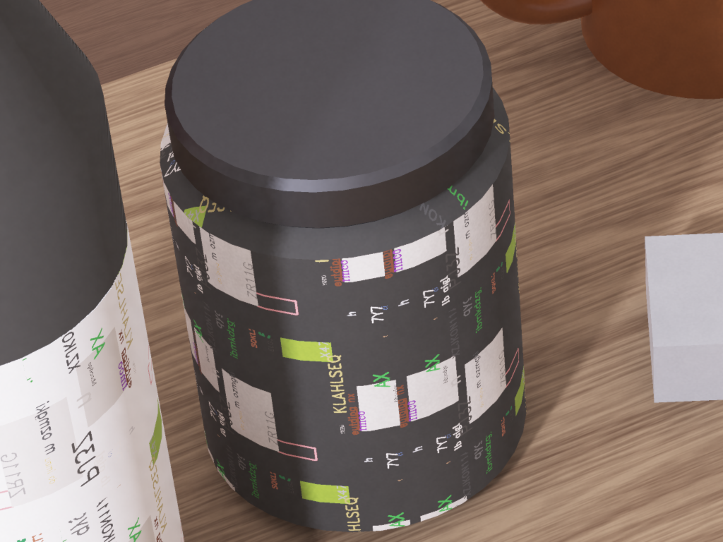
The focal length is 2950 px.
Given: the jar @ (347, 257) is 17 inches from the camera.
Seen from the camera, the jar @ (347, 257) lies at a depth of 17 inches.
